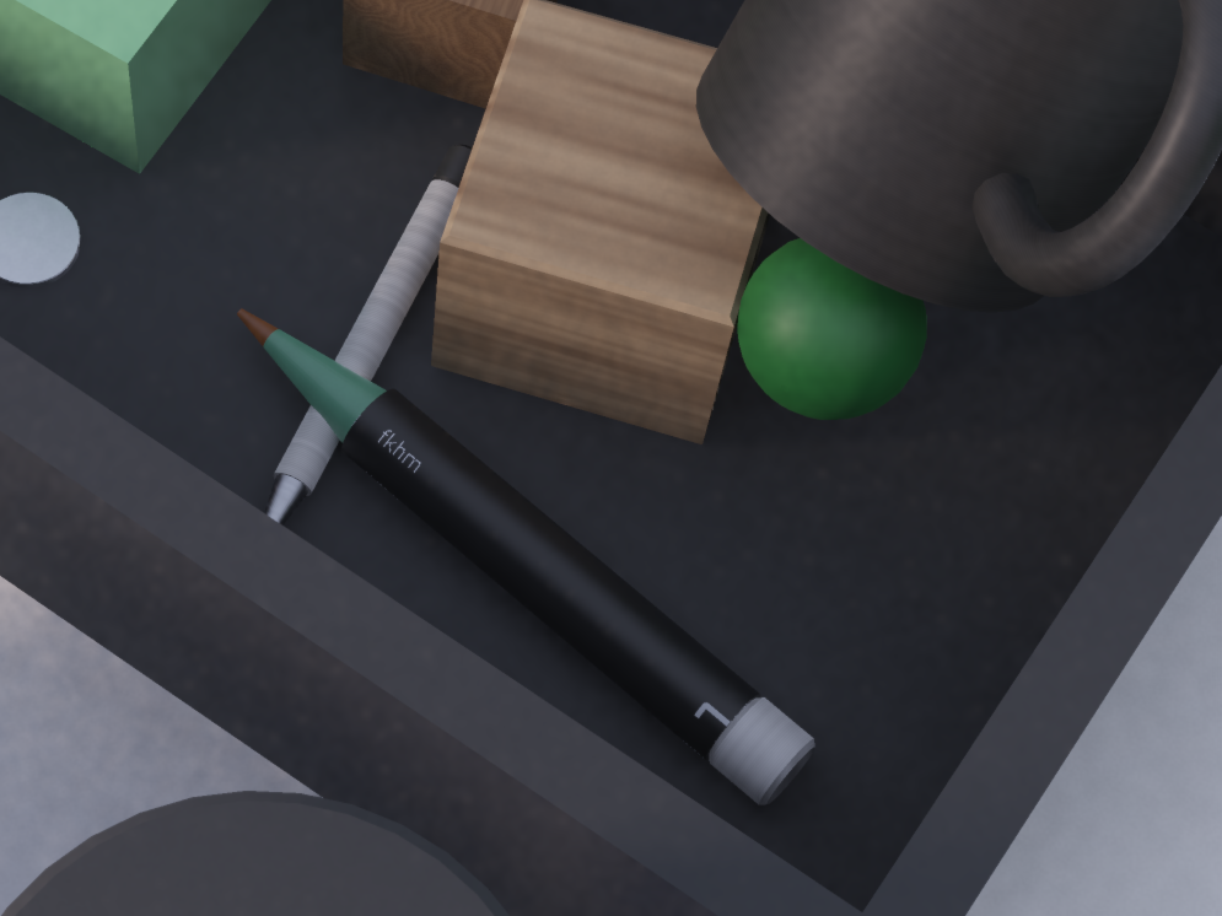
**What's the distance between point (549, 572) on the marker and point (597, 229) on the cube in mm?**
61 mm

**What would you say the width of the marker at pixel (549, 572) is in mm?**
15 mm

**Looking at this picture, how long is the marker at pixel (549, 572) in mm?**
131 mm

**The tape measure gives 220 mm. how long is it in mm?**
220 mm

